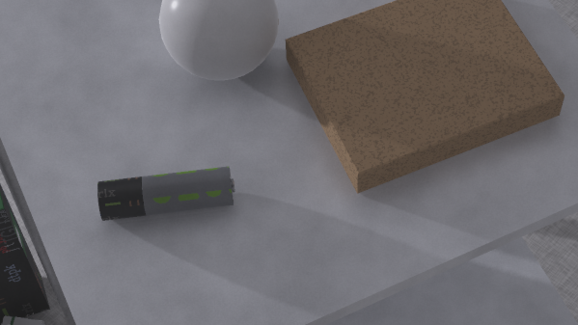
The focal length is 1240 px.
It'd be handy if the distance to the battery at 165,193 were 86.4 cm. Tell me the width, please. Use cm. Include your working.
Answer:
Distance ~ 65.0 cm
Edges: (163, 173), (168, 212)
Apparent size = sqrt((168 - 163)**2 + (212 - 173)**2) = 39 px
Real size = distance * apparent size / focal length = 65.0 * 39 / 1240 = 2.0 cm
